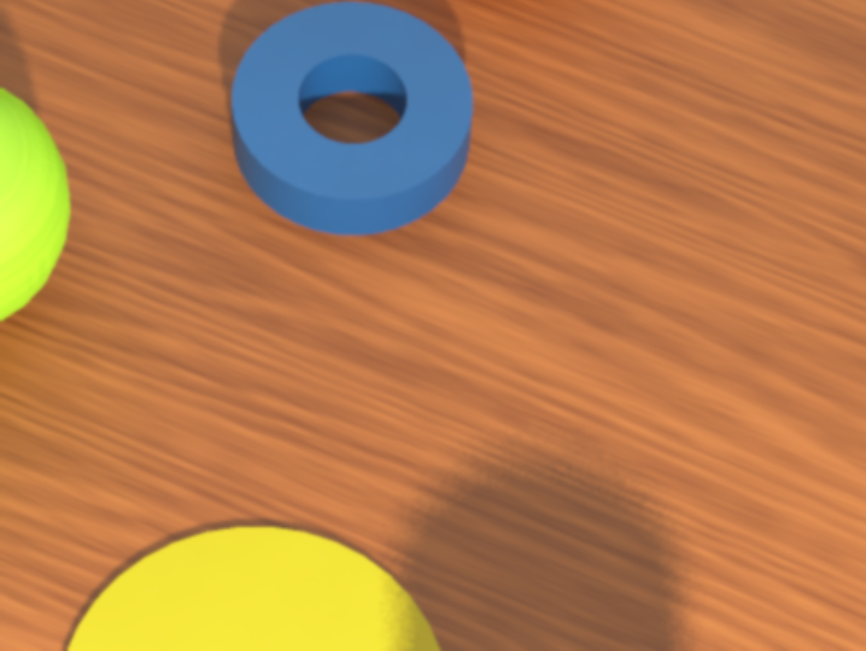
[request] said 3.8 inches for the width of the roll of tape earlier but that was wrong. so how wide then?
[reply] About 2.7 inches.
